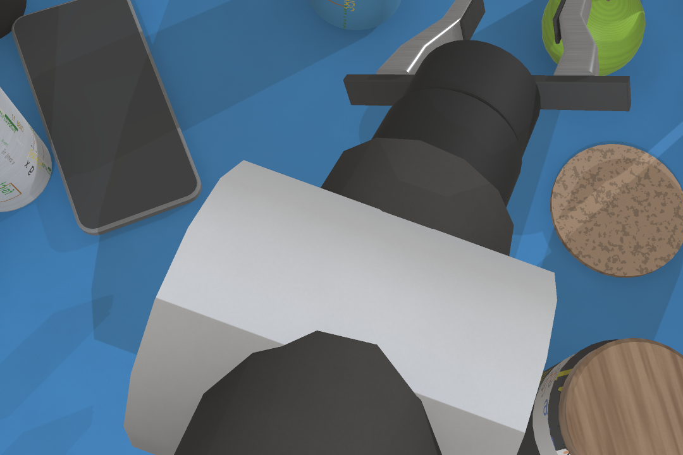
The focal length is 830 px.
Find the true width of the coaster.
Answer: 8.6cm
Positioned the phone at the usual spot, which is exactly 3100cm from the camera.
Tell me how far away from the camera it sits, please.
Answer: 3100cm can't be right. It looks like about 50cm.
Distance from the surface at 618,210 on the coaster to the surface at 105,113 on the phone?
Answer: 31.9cm
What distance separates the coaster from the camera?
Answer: 51.7cm
